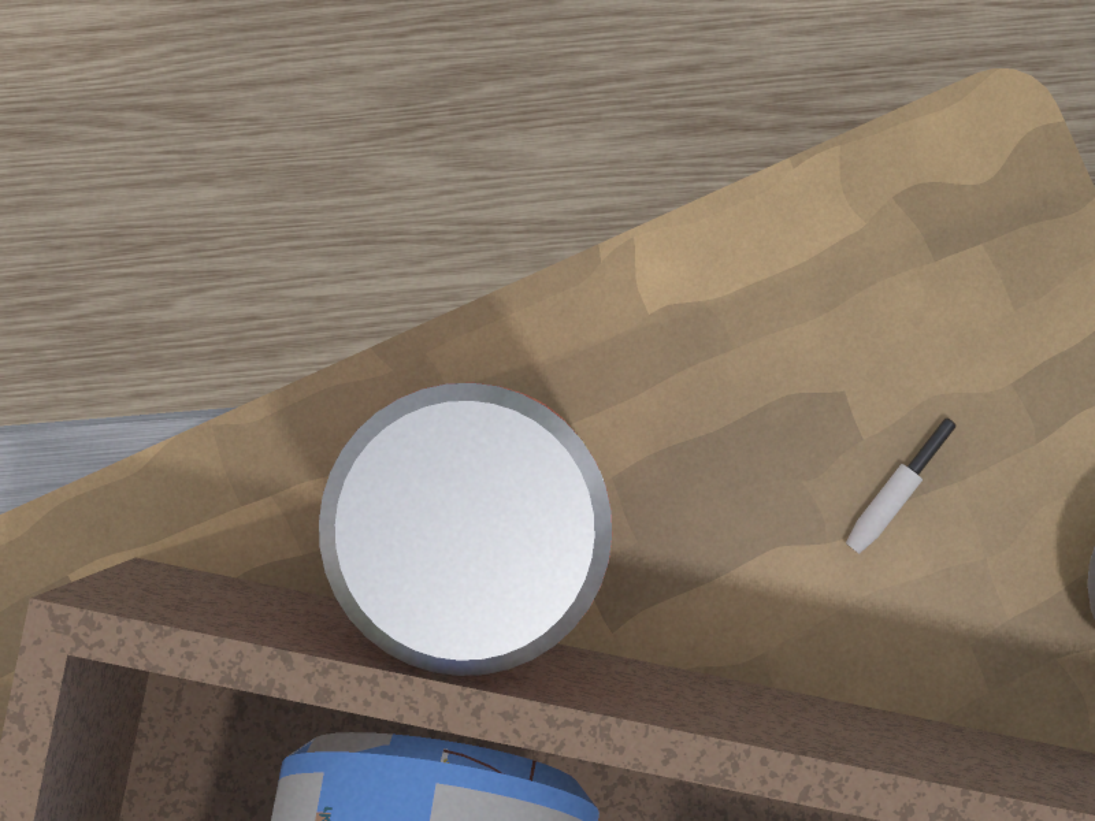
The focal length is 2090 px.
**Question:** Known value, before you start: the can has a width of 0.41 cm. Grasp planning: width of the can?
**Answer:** 0.41 cm can't be right. It looks like about 6.5 cm.

